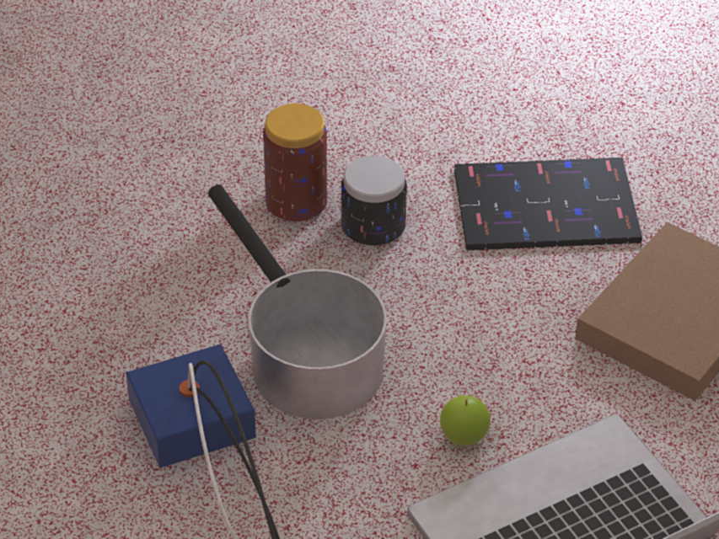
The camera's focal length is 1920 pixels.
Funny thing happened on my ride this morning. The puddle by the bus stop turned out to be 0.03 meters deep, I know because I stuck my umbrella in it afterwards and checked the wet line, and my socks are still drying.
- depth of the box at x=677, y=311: 2.45 meters
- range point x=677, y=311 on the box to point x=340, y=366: 0.46 meters
